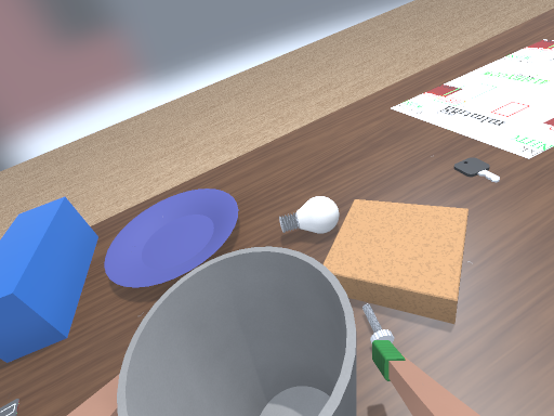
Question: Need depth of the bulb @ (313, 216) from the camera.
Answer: Estimated at 28.7 centimetres.

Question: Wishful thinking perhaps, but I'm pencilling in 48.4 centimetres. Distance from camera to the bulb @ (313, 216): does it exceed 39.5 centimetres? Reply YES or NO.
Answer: NO

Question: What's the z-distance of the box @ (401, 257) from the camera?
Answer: Approximately 22.7 centimetres.

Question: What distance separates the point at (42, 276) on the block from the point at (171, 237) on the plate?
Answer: roughly 12.1 centimetres

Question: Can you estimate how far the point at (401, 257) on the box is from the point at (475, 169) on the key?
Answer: Roughly 15.5 centimetres in a straight line.

